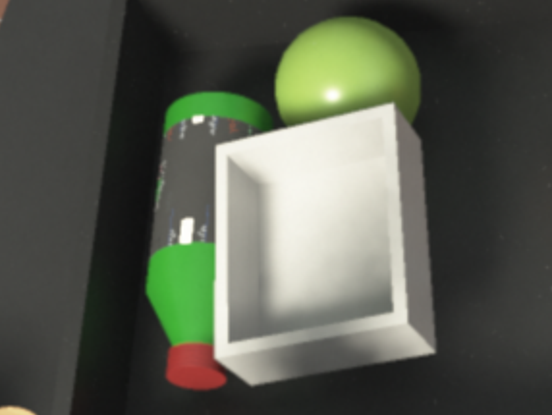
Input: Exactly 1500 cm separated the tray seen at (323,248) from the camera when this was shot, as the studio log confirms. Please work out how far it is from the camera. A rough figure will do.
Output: About 72 cm, going by the photo. Is 1500 cm a typo?
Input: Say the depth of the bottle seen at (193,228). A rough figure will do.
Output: Around 73 cm.
